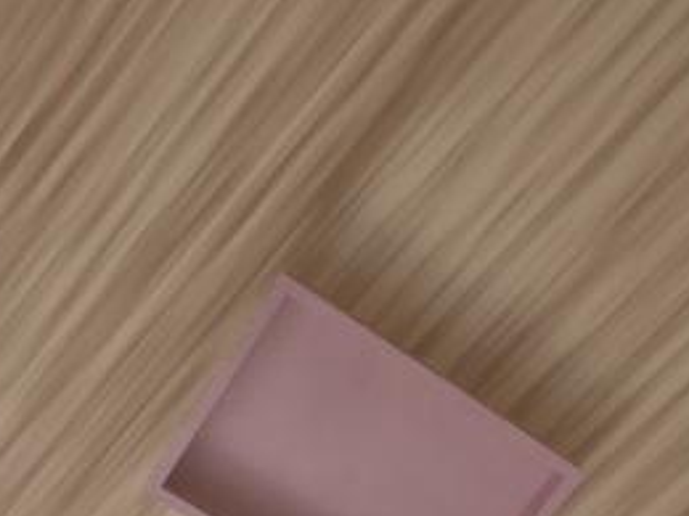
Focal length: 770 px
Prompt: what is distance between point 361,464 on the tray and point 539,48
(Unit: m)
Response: 0.117 metres.

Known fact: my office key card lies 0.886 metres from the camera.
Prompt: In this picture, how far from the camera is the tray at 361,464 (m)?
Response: 0.212 metres.

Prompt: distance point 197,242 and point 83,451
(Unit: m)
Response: 0.069 metres.

